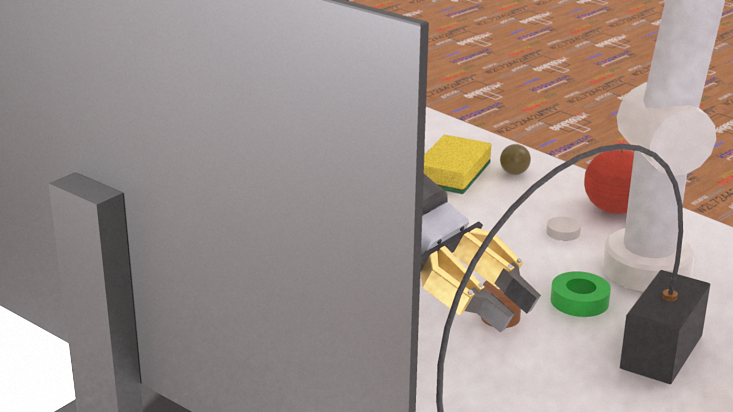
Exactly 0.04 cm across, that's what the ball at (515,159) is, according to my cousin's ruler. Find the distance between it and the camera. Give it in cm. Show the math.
0.04 cm can't be right, so I'll go by the picture.
Real size ≈ 3.9 cm
Edge pixels: (500, 159), (530, 159)
Size in pixels = 530 − 500 = 30 px
Focal length ≈ 1220 px
Distance = focal length × real size / size in pixels = 1220 × 3.9 / 30 = 158.6 cm
